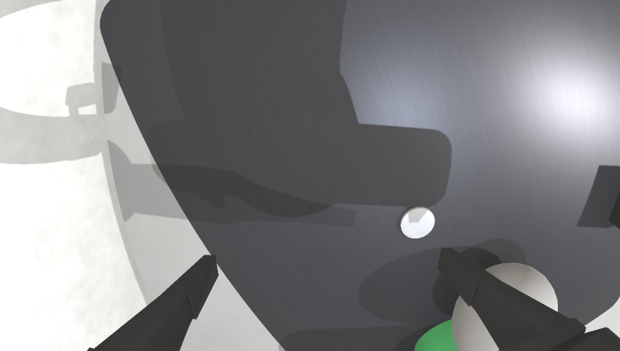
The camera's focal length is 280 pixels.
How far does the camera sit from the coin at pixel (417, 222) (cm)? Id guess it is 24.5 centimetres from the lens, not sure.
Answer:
13.6
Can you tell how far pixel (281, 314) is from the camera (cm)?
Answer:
17.8
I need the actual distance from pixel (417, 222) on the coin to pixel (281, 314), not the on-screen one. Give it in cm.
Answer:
11.4
